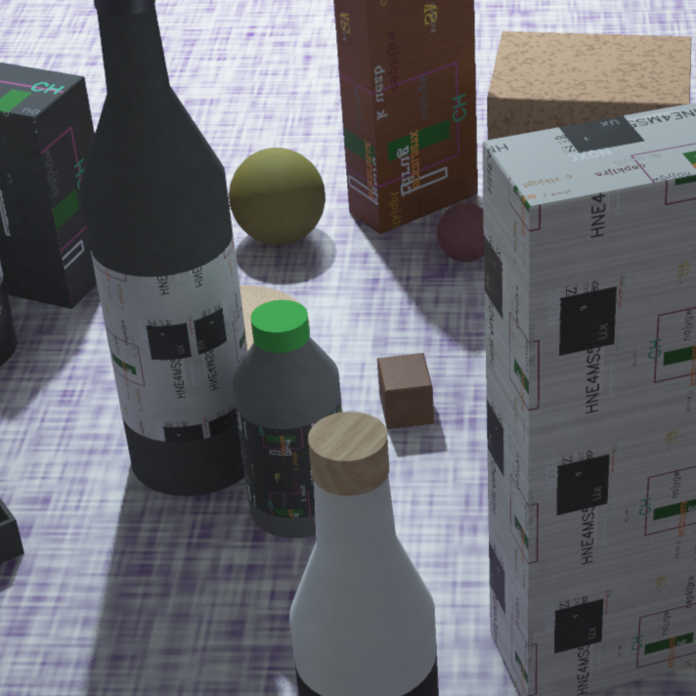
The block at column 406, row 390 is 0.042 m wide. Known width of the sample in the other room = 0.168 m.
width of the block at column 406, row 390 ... 0.042 m
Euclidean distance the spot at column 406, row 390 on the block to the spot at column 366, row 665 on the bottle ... 0.456 m
